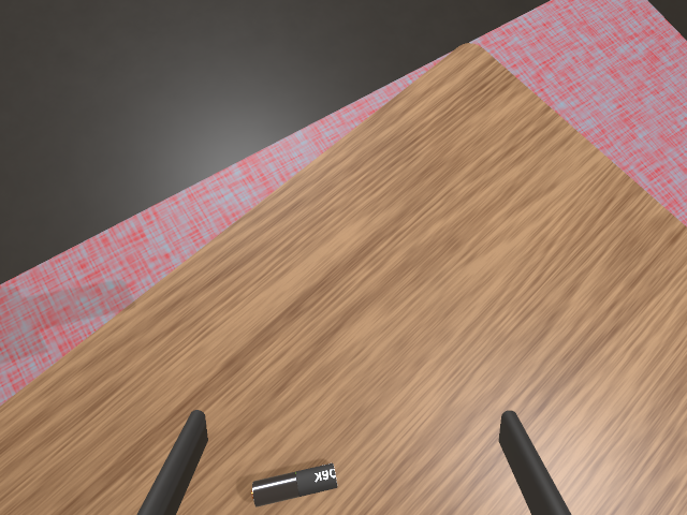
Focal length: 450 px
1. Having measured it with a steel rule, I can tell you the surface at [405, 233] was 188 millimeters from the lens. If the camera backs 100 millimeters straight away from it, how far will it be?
288 millimeters
